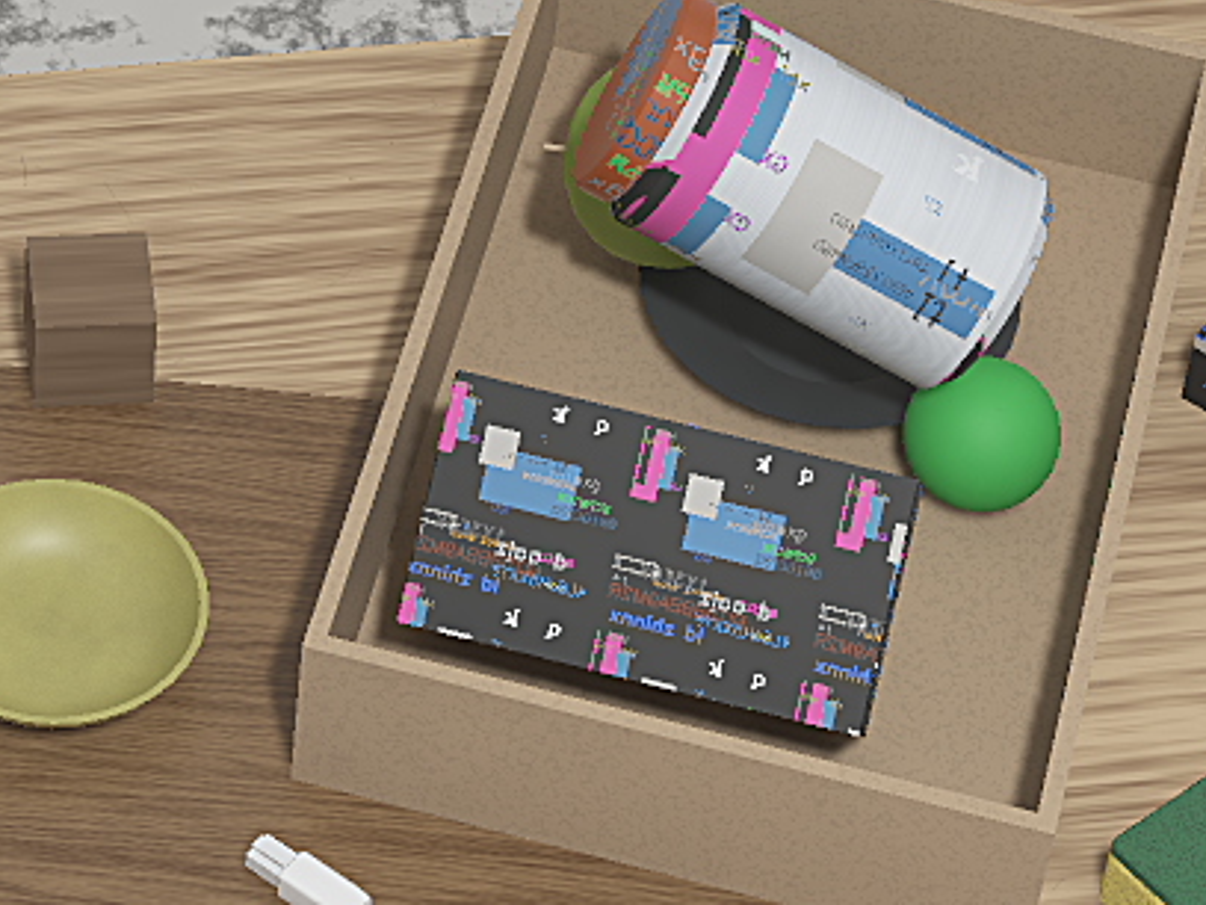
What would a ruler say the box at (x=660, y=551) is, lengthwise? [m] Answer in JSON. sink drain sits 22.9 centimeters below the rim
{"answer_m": 0.17}
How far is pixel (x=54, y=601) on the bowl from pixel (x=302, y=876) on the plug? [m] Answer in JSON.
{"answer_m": 0.15}
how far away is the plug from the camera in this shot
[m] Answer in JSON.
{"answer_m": 2.04}
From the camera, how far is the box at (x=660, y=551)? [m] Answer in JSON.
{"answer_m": 2.05}
